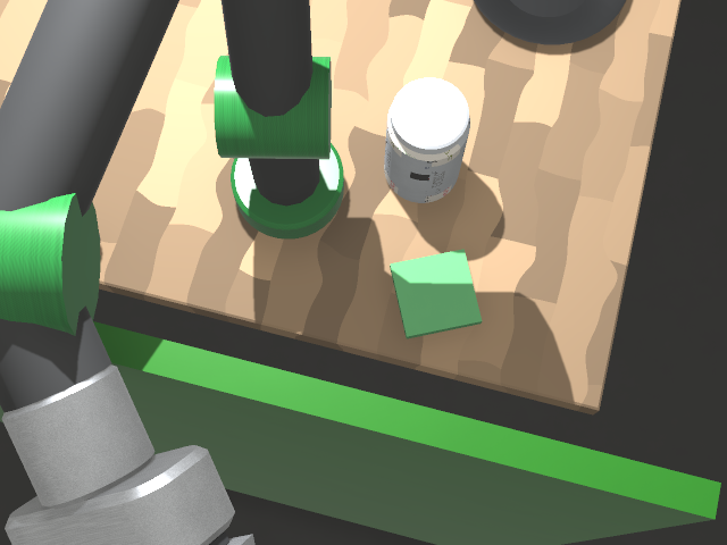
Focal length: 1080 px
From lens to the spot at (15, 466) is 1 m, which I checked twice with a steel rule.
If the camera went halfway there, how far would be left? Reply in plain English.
It works out to 0.5 m.
